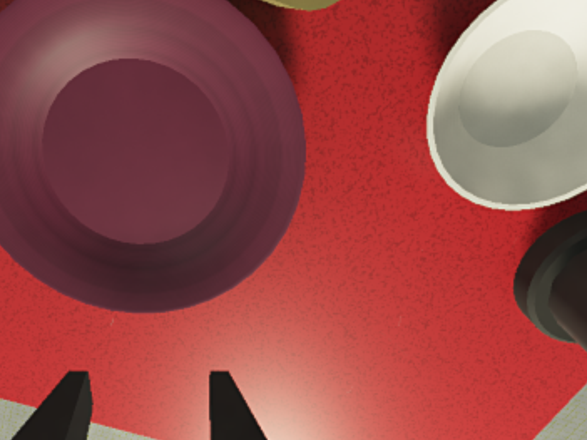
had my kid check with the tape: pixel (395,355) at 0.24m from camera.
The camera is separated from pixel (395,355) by 0.24m.
